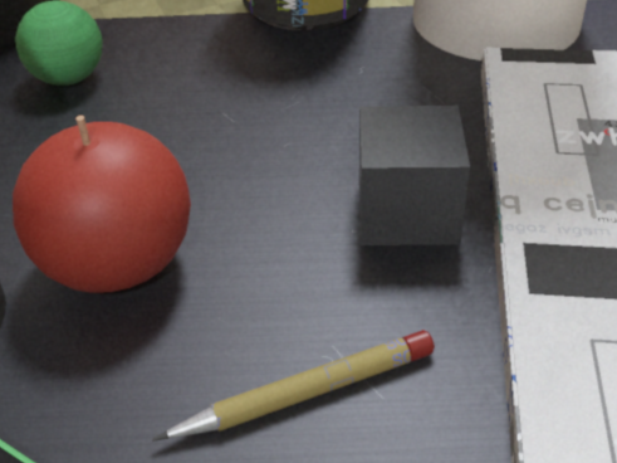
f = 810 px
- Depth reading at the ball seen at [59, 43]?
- 37 centimetres.
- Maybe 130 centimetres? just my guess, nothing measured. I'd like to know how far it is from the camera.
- About 37 centimetres.
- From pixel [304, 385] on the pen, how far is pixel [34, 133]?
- About 19.2 centimetres apart.
